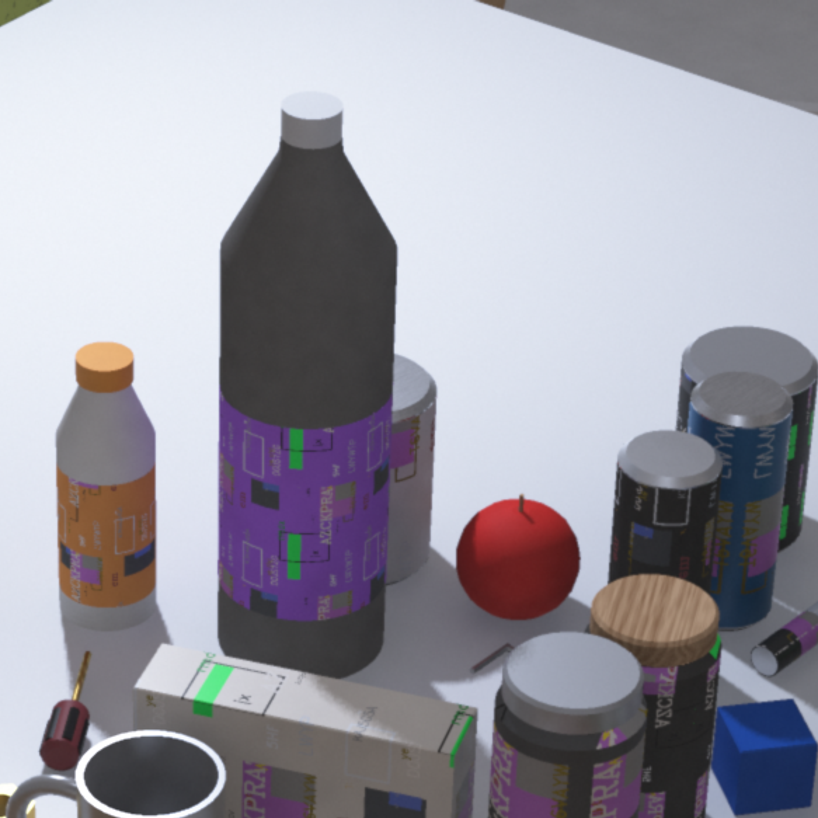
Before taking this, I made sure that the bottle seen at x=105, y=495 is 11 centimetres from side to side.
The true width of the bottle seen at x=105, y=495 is 11 centimetres.
